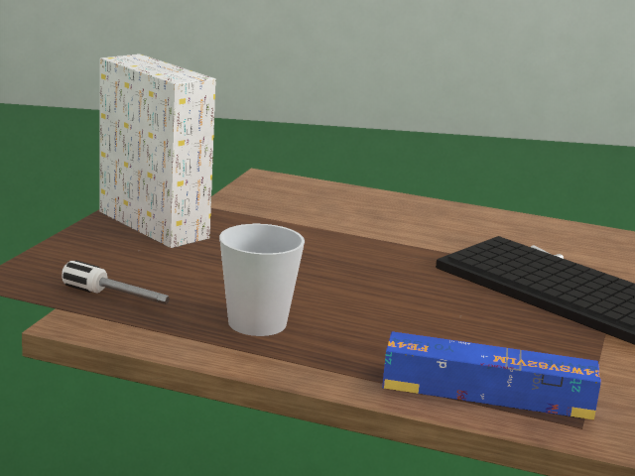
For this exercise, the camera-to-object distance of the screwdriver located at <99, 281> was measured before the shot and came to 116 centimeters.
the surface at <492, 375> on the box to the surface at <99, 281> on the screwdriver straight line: 44 centimeters
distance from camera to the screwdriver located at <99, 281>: 116 centimeters
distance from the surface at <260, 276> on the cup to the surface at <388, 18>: 352 centimeters
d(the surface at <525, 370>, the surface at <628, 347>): 21 centimeters
